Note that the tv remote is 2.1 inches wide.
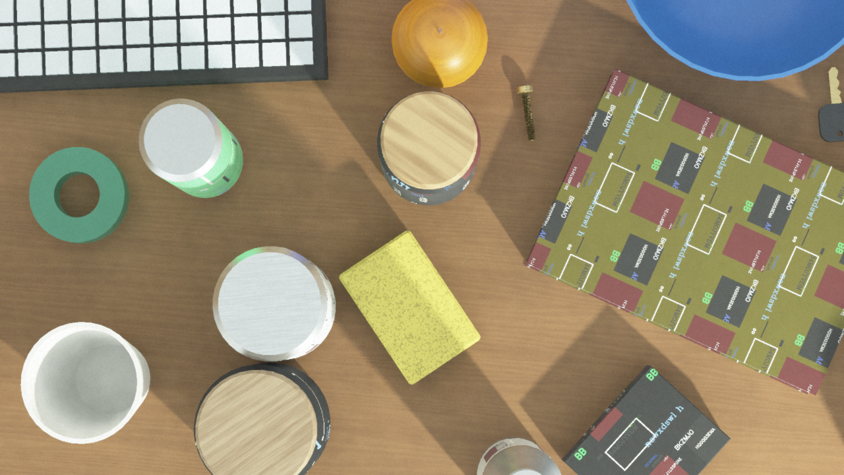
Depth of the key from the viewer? 48.4 inches
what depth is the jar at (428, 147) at 43.7 inches
